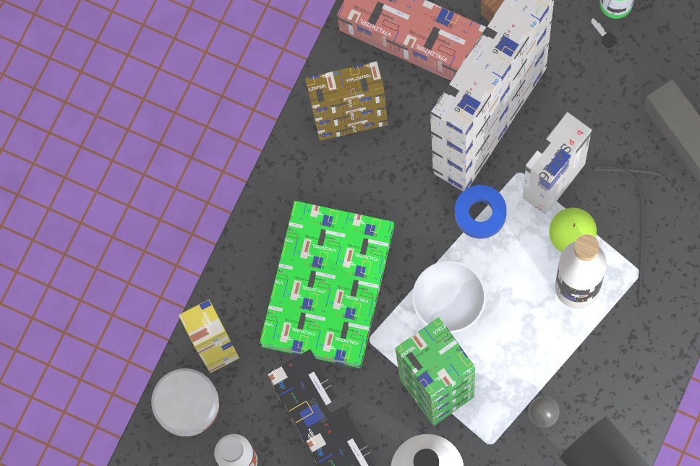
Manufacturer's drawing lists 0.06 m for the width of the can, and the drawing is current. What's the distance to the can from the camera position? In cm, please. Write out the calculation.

True size ≈ 6.0 cm (given)
Opposite edges: (161, 378), (209, 426)
Size in pixels = sqrt((209 - 161)^2 + (426 - 378)^2) = 68 px
Focal length ≈ 2290 px
Distance from the camera = focal length * true size / size in pixels = 2290 * 6.0 / 68 = 202.1 cm
